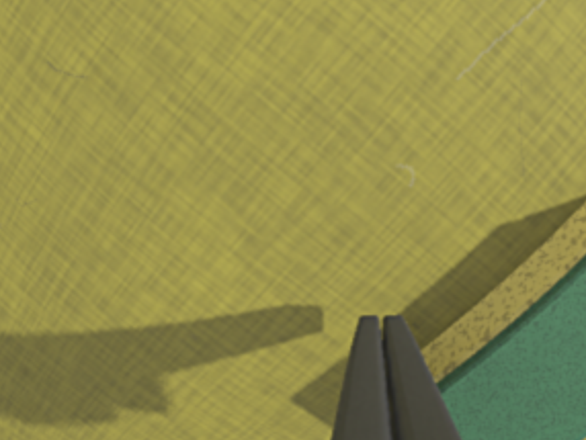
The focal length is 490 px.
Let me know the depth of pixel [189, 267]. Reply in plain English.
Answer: The depth is 0.166 m.
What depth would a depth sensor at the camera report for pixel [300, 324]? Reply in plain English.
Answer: That's 0.169 m.
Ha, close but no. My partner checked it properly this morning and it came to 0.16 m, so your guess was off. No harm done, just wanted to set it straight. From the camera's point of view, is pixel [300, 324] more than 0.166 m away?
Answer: No.
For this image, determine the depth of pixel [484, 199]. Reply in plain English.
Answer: 0.14 m from the camera.
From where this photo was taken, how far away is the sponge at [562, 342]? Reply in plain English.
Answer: That's 0.125 m.
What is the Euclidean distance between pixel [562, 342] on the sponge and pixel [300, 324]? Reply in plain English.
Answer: 0.082 m
